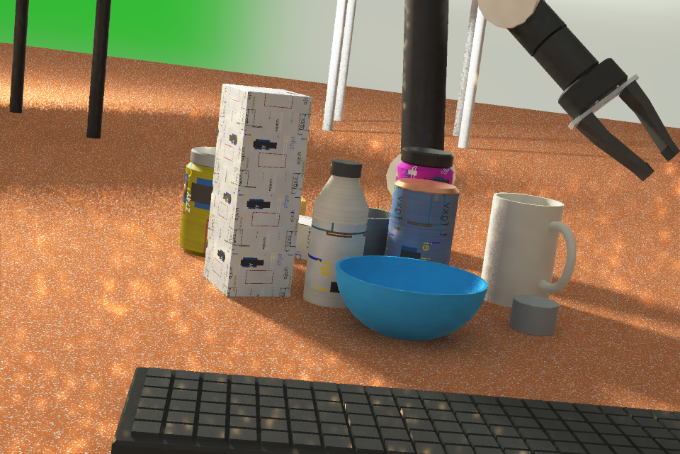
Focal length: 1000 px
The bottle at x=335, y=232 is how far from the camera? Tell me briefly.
94.9 cm.
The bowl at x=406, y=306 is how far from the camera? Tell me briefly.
84.2 cm, roughly.
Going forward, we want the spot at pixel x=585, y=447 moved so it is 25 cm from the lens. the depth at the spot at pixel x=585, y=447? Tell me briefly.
Estimated at 64.2 cm.
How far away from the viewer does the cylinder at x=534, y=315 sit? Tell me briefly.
It's 94.8 cm away.
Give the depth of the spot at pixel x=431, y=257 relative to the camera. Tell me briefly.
I'd say 98.8 cm.
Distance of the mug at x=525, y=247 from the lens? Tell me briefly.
The camera is 103.6 cm from the mug at x=525, y=247.
